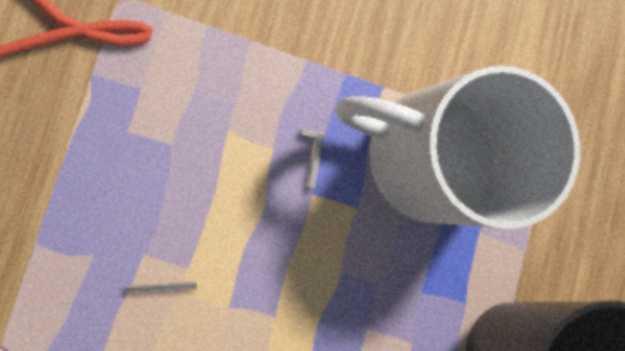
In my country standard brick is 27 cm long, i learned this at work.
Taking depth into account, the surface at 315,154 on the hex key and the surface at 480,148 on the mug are 10.2 cm apart.
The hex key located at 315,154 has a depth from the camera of 39.4 cm.
